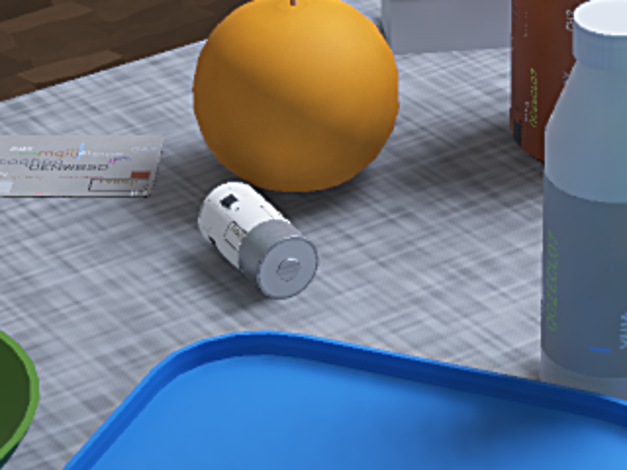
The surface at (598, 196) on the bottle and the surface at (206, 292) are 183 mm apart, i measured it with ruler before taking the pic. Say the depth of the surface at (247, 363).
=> 932 mm
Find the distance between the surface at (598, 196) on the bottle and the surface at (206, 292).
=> 183 mm
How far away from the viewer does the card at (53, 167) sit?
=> 1073 mm
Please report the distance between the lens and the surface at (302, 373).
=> 925 mm
